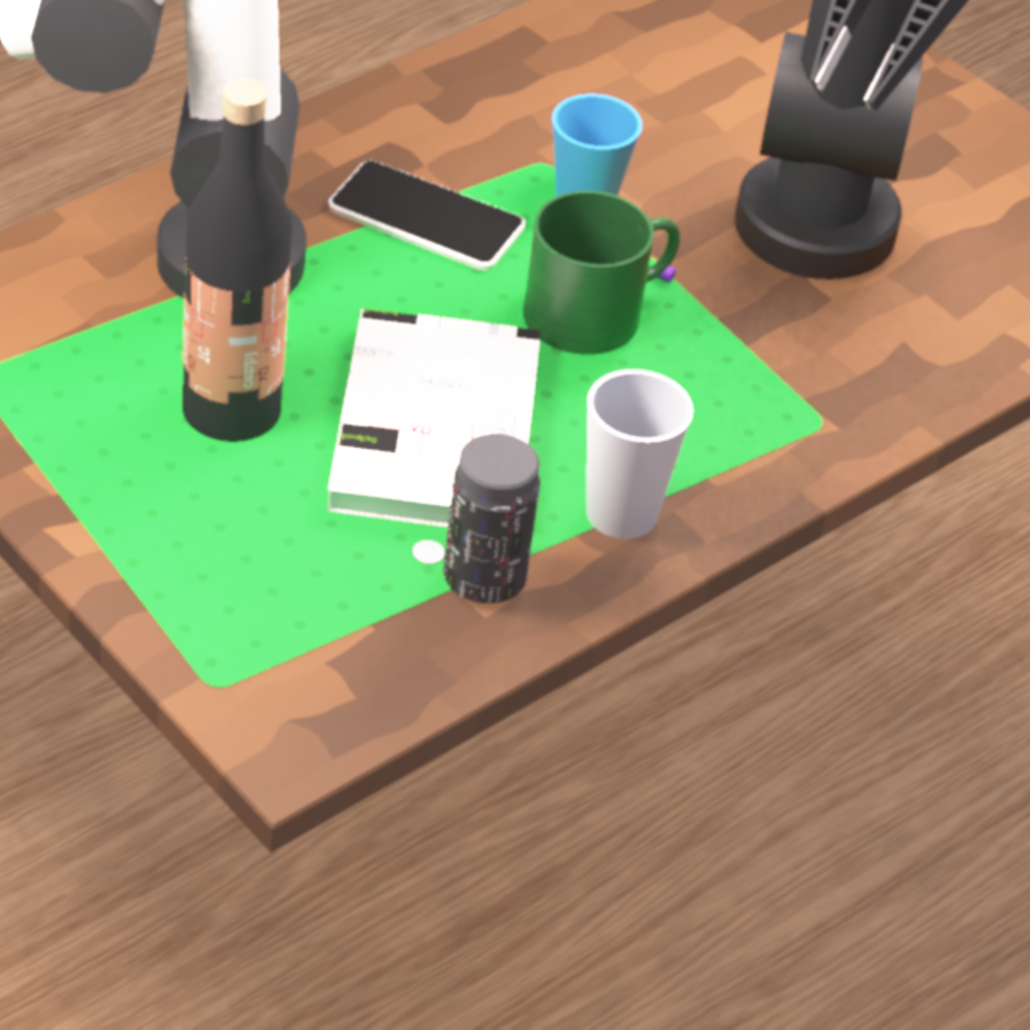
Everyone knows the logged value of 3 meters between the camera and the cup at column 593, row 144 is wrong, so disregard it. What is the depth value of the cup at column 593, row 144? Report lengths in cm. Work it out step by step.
Physical span ≈ 6.4 cm
Edge pixels: (554, 145), (634, 145)
Span in pixels = 634 - 554 = 80 px
Focal length ≈ 2890 px
Distance = focal length * physical span / span in pixels = 2890 * 6.4 / 80 = 231.2 cm
